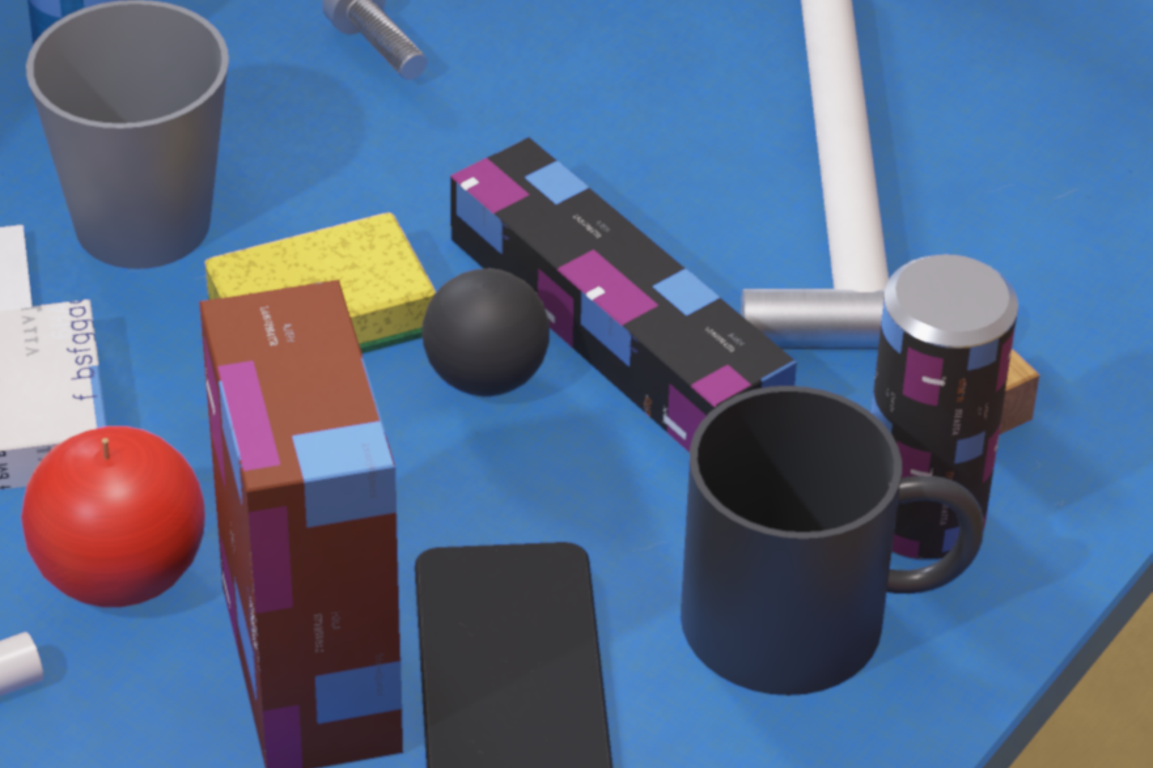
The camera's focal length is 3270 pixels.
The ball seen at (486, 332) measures 0.06 m across.
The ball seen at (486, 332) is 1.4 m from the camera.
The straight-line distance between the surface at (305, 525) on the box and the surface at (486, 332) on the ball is 0.23 m.
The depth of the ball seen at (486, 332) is 1.4 m.
